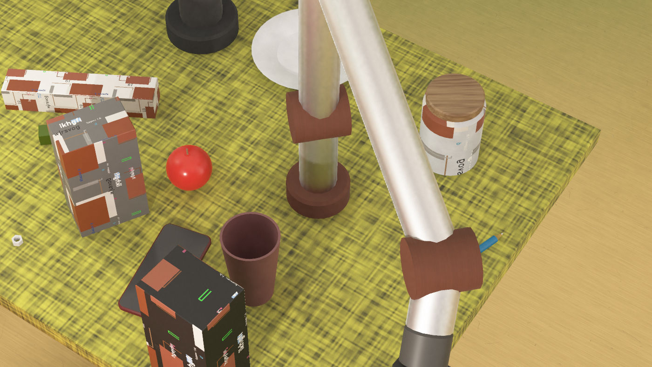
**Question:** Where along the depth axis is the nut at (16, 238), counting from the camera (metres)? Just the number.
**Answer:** 1.62

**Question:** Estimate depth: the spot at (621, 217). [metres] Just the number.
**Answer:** 2.43

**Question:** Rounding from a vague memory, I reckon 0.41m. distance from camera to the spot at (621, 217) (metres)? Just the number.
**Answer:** 2.43

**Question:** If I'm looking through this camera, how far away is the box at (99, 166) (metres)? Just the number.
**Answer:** 1.54

